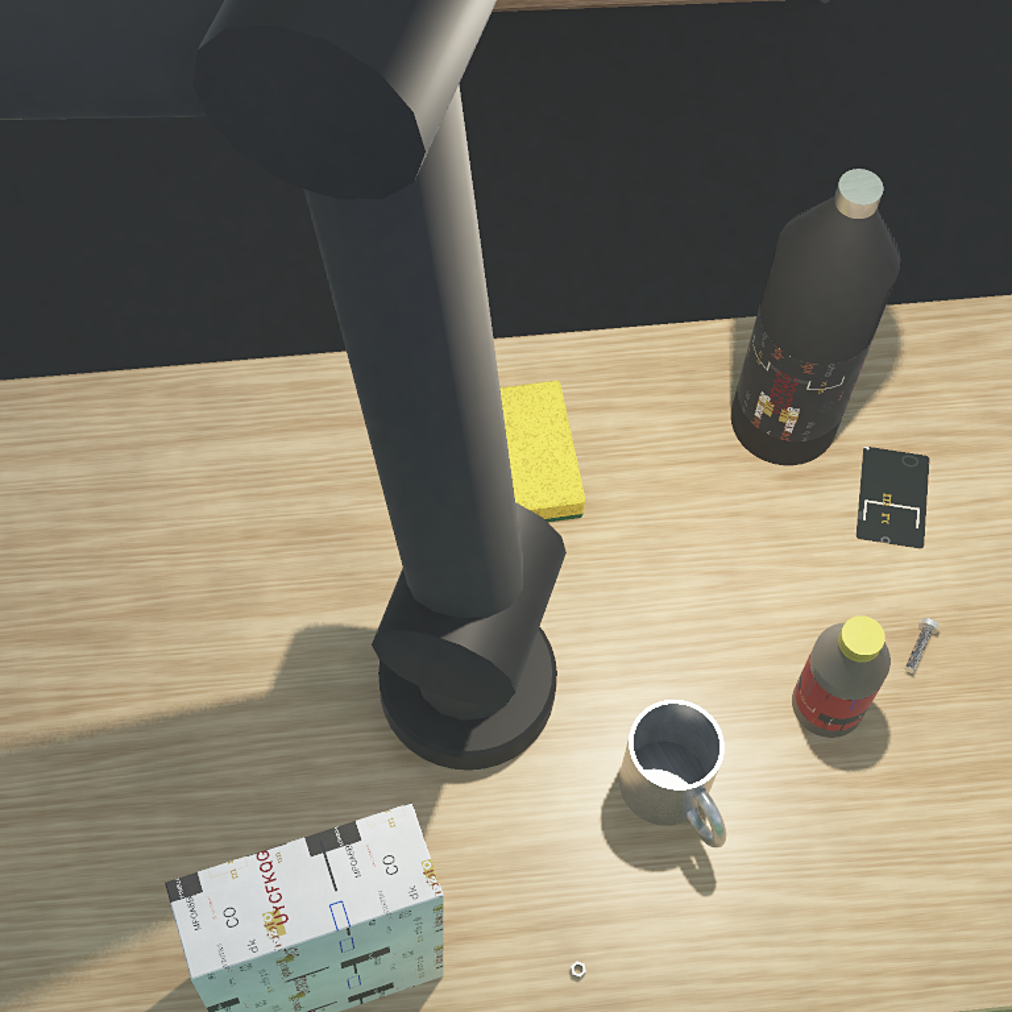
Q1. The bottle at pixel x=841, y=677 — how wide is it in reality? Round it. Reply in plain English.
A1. The span of the bottle at pixel x=841, y=677 from edge to edge is 2 inches.

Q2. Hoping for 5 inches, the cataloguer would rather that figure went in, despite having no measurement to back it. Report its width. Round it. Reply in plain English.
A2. Width-wise, the bottle at pixel x=841, y=677 comes in at 2 inches.

